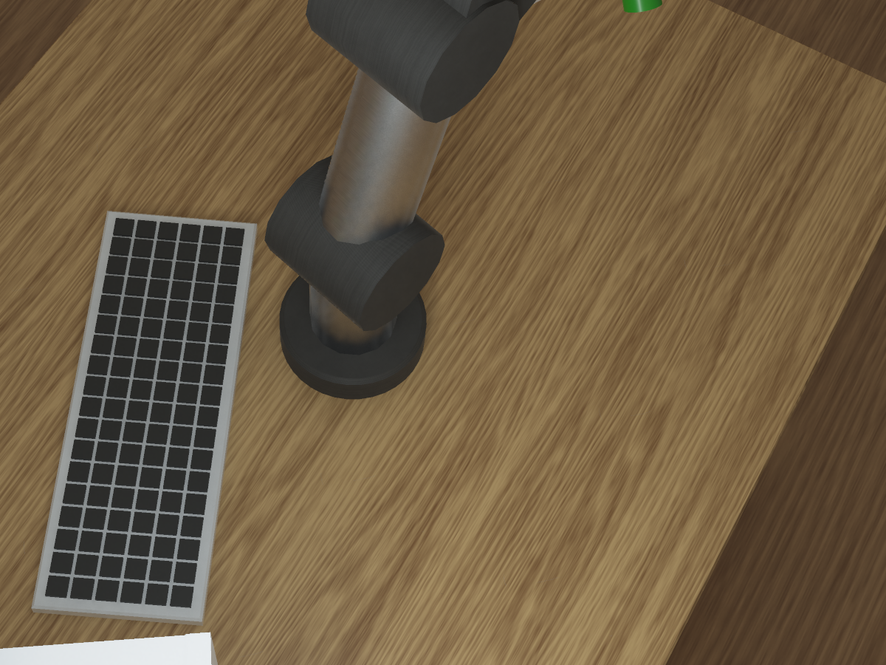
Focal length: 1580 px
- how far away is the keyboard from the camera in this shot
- 128 cm
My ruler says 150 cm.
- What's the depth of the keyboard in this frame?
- 150 cm
